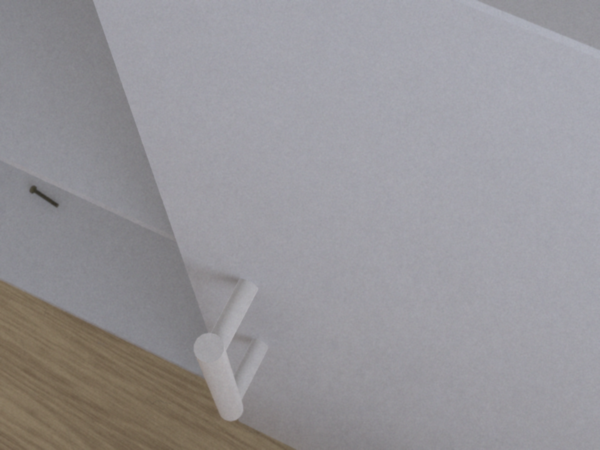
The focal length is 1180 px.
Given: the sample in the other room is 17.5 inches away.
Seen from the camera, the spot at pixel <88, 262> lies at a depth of 30.7 inches.
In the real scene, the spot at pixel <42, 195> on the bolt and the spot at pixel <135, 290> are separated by 3.6 inches, point to point.
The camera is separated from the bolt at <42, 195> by 31.2 inches.
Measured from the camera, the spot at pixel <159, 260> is 30.7 inches away.
